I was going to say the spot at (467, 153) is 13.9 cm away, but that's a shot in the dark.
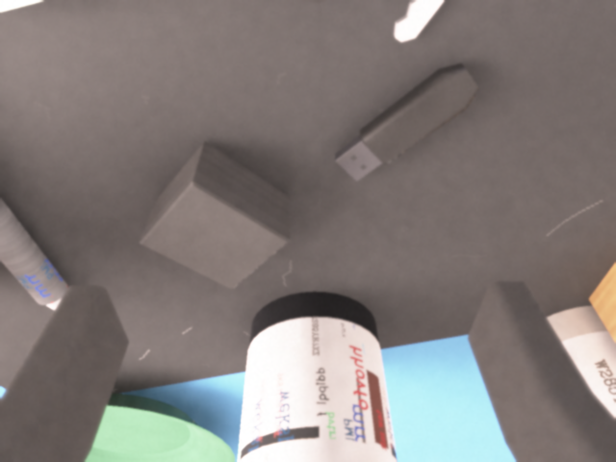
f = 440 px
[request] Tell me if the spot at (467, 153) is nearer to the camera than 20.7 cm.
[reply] Yes.
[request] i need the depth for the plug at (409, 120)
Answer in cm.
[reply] 13.7 cm.
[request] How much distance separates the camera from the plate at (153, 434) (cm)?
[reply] The plate at (153, 434) sits about 30.6 cm away.
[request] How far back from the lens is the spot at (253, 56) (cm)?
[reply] Looks like 13.1 cm.
